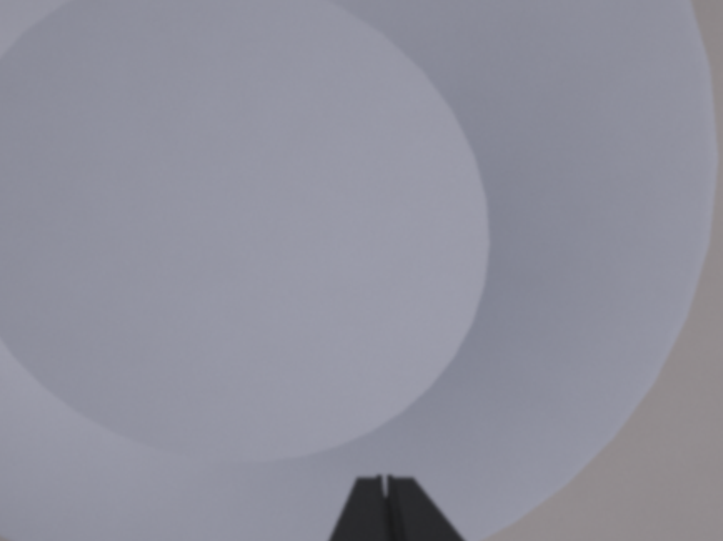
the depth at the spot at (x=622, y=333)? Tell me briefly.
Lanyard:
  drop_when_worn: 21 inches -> Close to 7 inches.
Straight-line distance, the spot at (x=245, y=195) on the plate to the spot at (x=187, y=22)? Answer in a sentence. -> That's roughly 1.8 inches.
